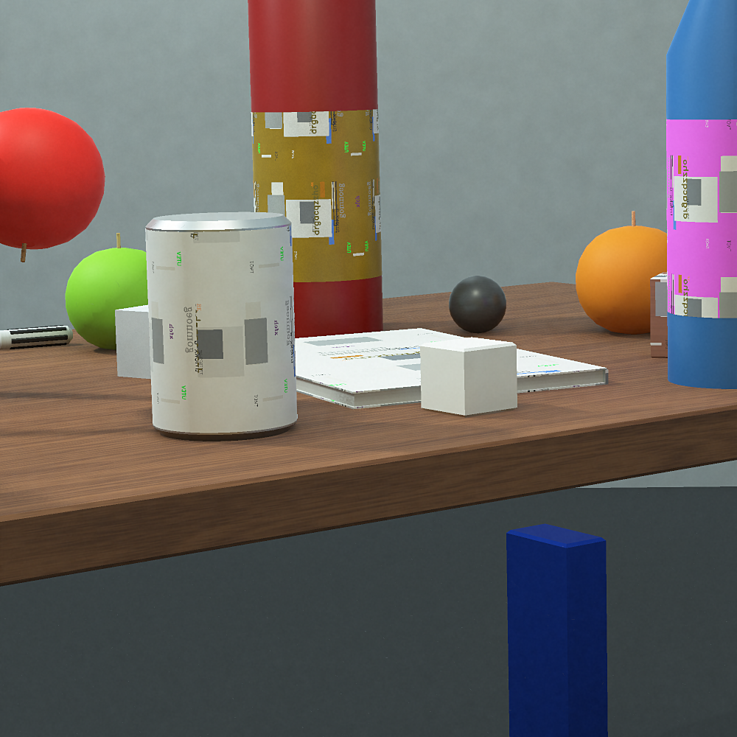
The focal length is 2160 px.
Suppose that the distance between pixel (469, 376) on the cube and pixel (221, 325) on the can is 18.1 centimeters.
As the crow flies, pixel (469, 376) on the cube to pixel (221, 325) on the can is 18.1 centimeters.
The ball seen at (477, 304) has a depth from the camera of 185.7 centimeters.
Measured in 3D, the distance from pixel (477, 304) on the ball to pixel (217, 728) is 211.9 centimeters.
